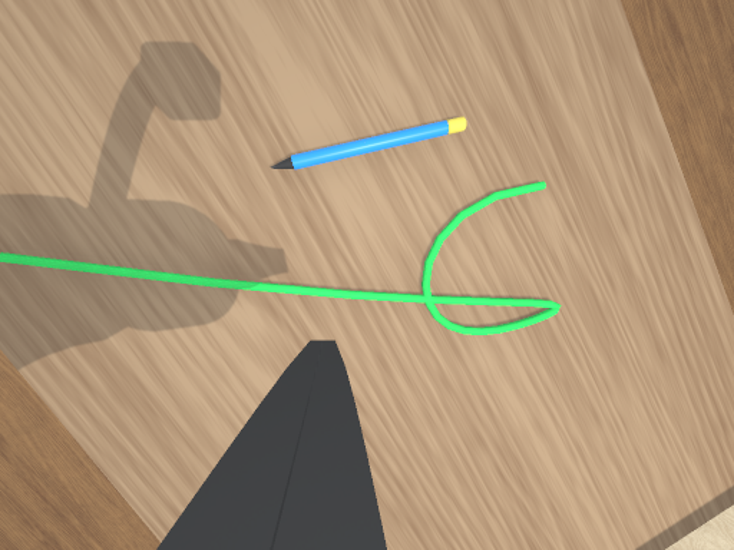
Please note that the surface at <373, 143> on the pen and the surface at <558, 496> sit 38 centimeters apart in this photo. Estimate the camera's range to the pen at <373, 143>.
The depth is 21.1 centimeters.
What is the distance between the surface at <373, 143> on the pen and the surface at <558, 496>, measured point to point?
I get 38 centimeters.
